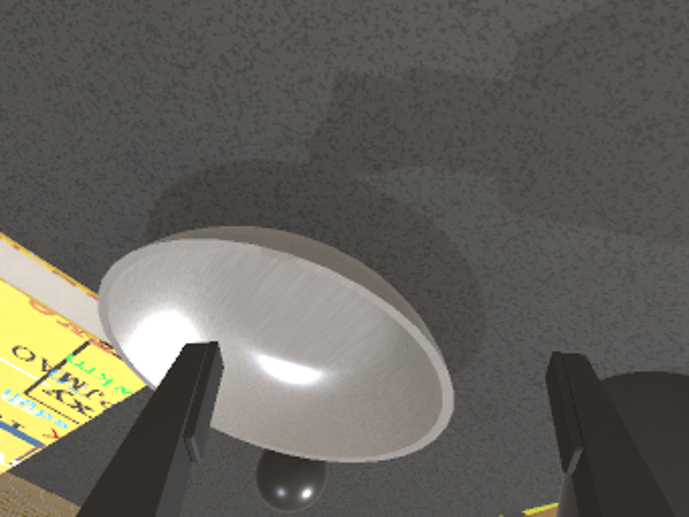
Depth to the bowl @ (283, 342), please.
Around 22.6 centimetres.
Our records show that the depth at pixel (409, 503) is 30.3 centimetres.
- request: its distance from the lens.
30.3 centimetres.
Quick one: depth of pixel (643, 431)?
Around 17.9 centimetres.
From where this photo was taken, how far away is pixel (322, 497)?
Around 32.3 centimetres.
